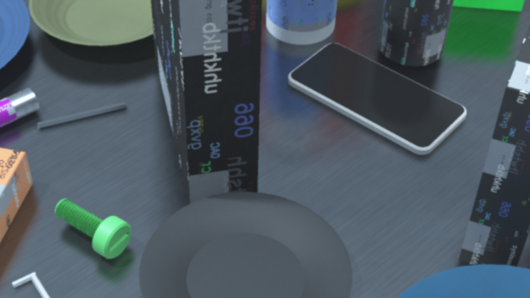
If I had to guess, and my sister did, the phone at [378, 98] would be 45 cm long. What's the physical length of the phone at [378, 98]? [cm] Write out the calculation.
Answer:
Distance from the camera ≈ 80.6 cm
Edges: (304, 62), (449, 134)
Span in pixels = √((449 − 304)² + (134 − 62)²) = 162 px
Focal length ≈ 910 px
Actual span = distance from the camera × span in pixels / focal length = 80.6 × 162 / 910 = 14.3 cm
